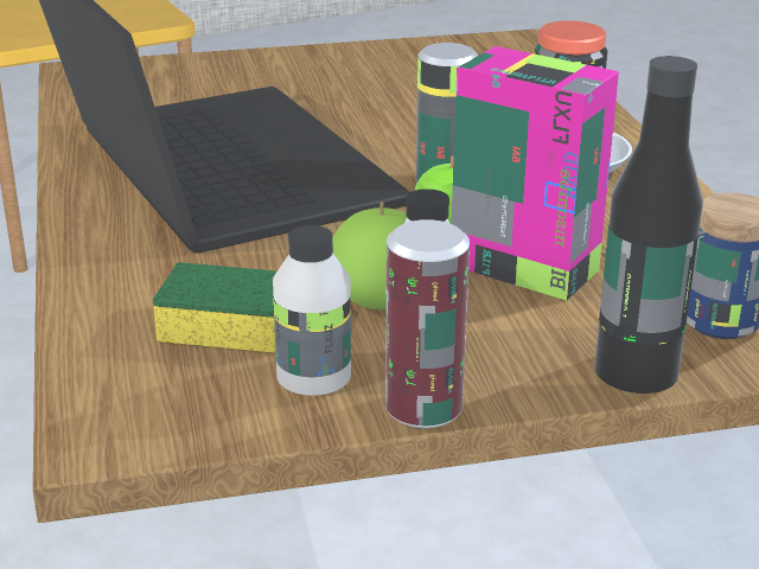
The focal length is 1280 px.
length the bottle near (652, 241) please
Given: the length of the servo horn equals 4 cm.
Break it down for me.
Depth ~ 85.6 cm
Opposite edges: (633, 391), (675, 56)
Size in pixels = sqrt((675 - 633)**2 + (391 - 56)**2) = 338 px
Actual size = depth * size in pixels / focal length = 85.6 * 338 / 1280 = 22.6 cm
